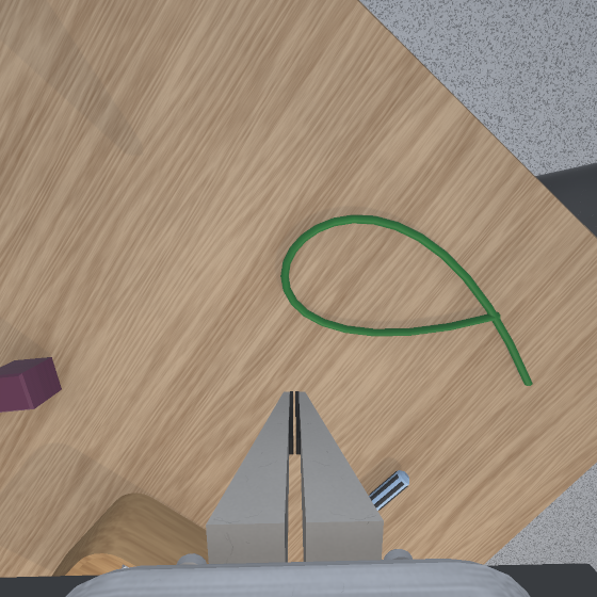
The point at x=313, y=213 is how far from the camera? 18.7 cm
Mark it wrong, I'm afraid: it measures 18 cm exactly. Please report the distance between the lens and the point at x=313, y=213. 18 cm
